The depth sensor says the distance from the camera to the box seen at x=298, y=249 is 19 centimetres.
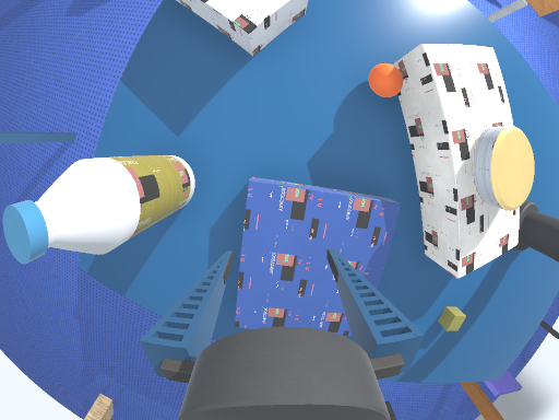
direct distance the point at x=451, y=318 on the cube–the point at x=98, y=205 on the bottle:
34.4 centimetres.
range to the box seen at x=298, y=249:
19 centimetres.
